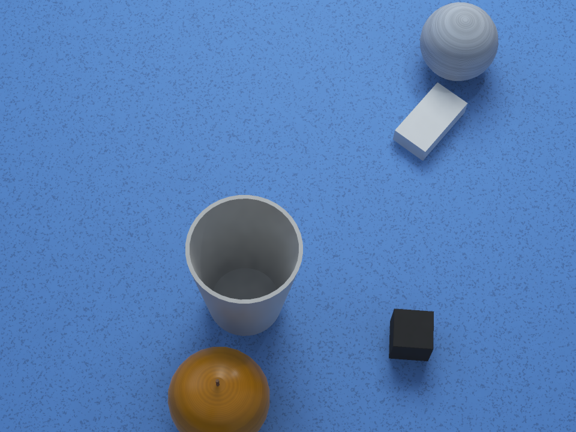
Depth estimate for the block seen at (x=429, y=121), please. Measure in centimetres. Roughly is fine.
99 cm
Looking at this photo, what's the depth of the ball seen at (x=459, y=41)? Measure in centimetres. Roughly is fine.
98 cm
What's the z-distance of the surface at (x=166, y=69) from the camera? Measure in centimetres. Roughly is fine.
103 cm
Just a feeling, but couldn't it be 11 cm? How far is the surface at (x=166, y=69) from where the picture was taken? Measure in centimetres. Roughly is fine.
103 cm
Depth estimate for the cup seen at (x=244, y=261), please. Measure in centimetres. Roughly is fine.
94 cm
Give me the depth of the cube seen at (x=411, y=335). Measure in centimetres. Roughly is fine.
90 cm
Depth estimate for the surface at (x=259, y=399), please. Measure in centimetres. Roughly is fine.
85 cm
